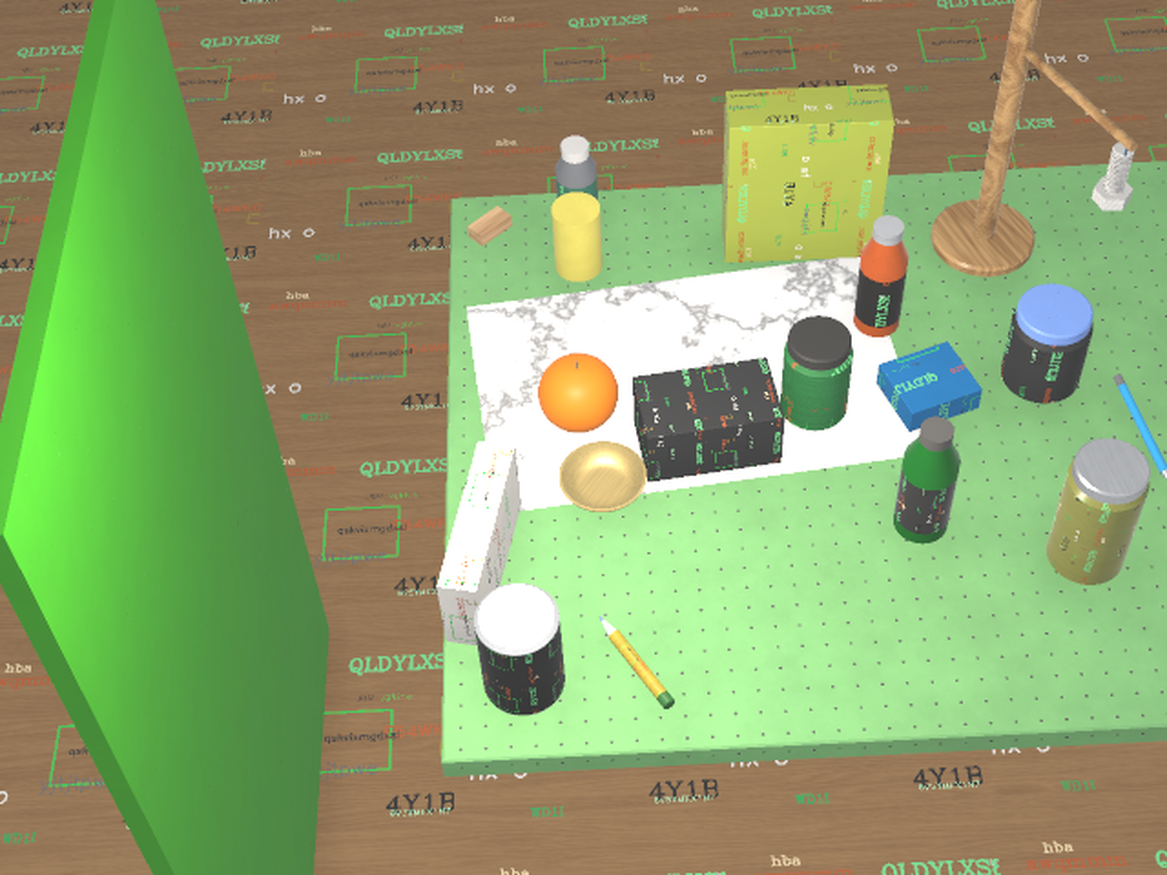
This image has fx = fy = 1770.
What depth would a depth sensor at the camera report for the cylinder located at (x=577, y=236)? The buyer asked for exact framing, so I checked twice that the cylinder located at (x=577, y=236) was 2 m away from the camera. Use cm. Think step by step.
Distance from the camera = 200.0 cm (given)
Answer: 200.0 cm
